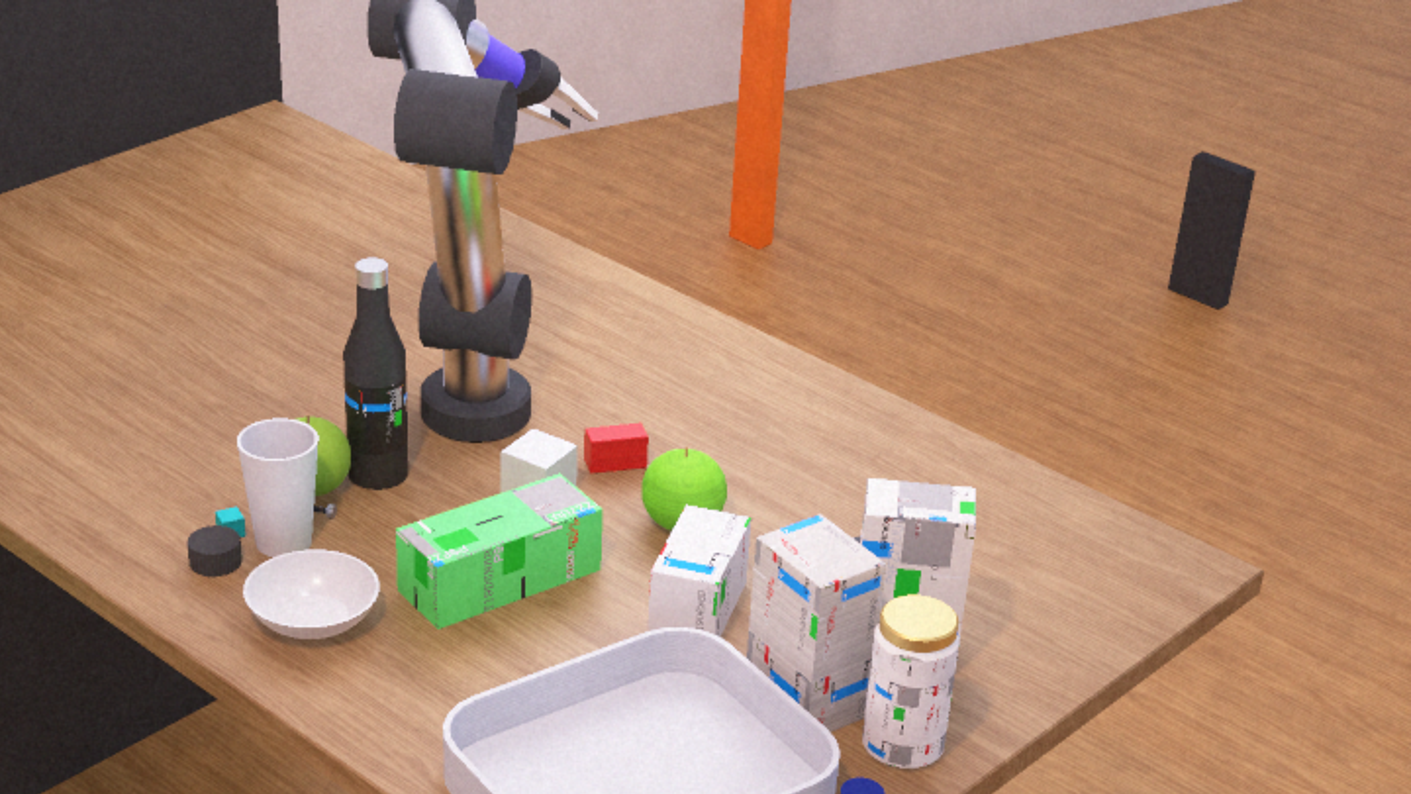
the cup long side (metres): 0.13
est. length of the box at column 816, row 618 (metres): 0.16
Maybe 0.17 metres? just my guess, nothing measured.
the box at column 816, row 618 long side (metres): 0.16
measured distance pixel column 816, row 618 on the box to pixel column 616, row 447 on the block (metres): 0.47
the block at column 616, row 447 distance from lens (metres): 2.33
